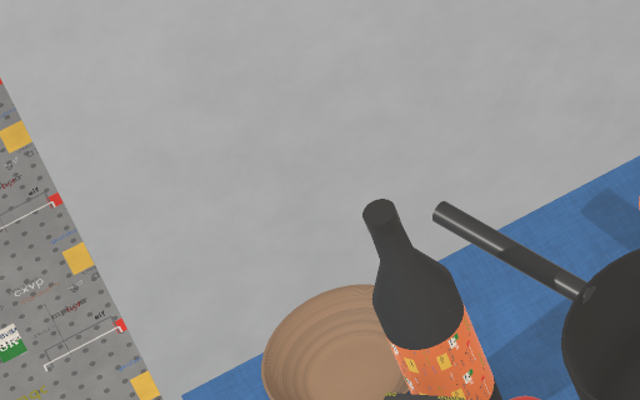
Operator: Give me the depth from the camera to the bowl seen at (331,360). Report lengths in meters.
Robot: ~4.28 m
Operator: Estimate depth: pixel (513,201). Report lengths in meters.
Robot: ~4.85 m
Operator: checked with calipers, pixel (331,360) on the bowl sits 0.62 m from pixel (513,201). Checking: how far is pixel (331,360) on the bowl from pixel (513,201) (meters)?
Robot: 0.62 m
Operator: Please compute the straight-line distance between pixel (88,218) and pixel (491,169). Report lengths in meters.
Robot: ~0.46 m
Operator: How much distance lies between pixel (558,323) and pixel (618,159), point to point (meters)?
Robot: ~0.66 m
